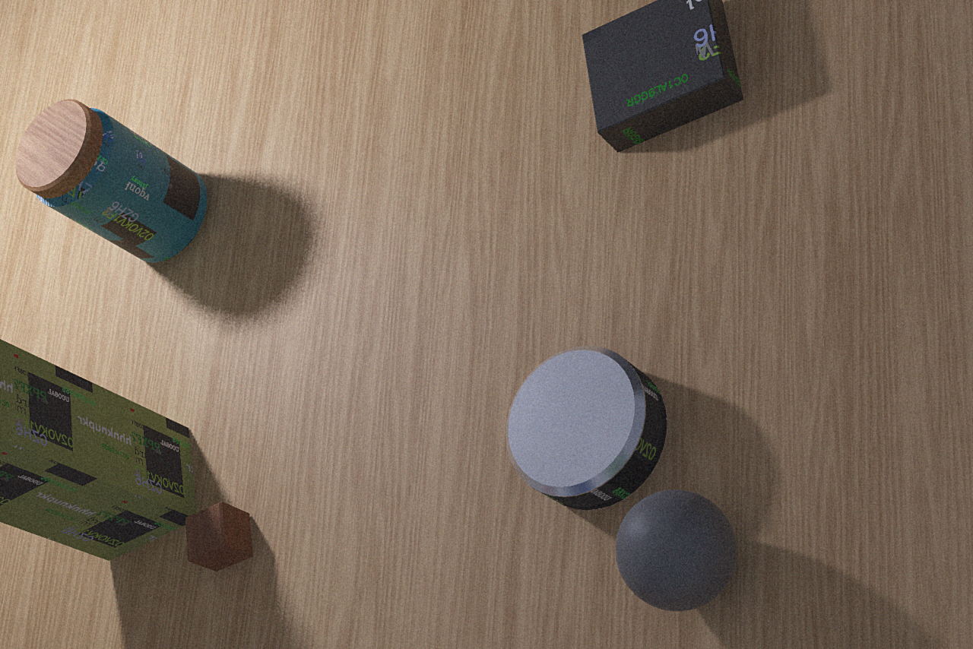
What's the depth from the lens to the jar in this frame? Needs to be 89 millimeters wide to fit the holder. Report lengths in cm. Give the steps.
Real size ≈ 7.1 cm
Edges: (84, 227), (139, 135)
Apparent size = √((139 − 84)² + (227 − 135)²) = 107 px
Focal length ≈ 1620 px
Depth = focal length × real size / apparent size = 1620 × 7.1 / 107 = 107.5 cm
